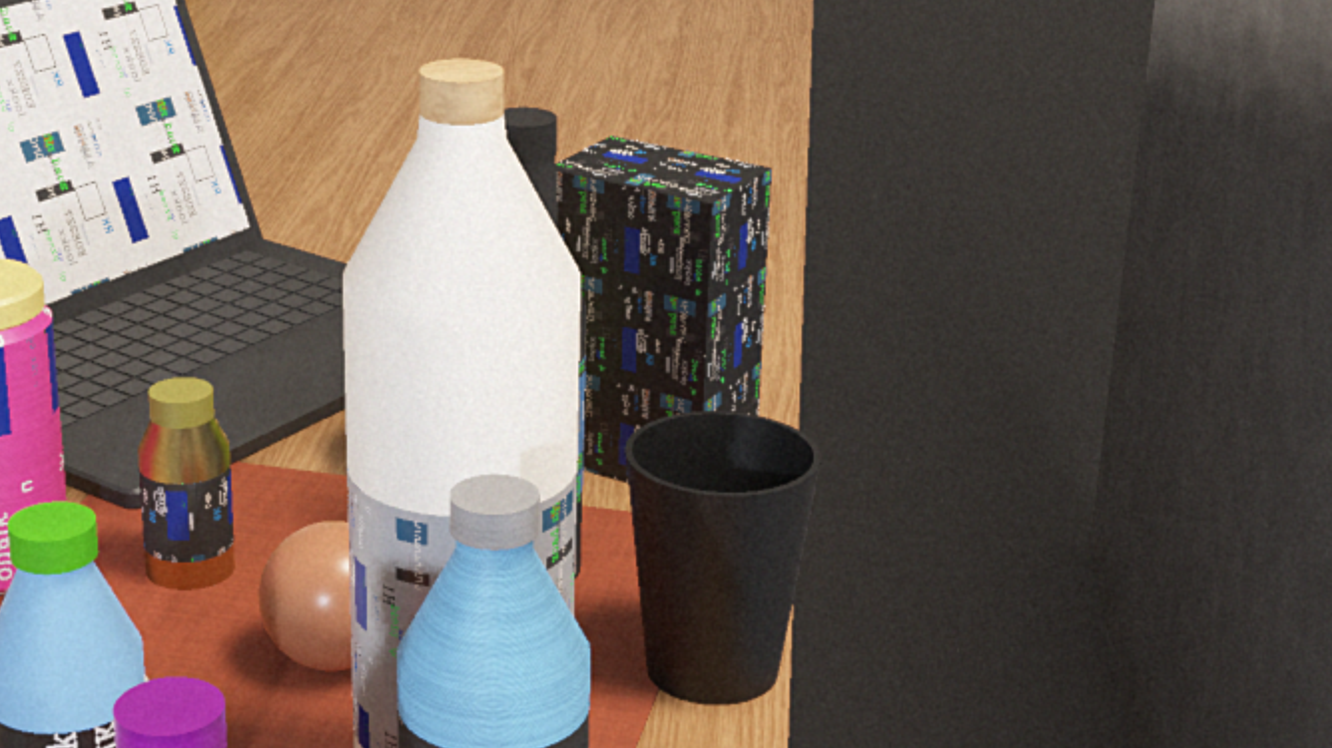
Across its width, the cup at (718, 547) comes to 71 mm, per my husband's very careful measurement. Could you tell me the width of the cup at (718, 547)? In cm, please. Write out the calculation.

Real span = 7.1 cm (your figure)
No estimate is needed, so the answer is 7.1 cm.
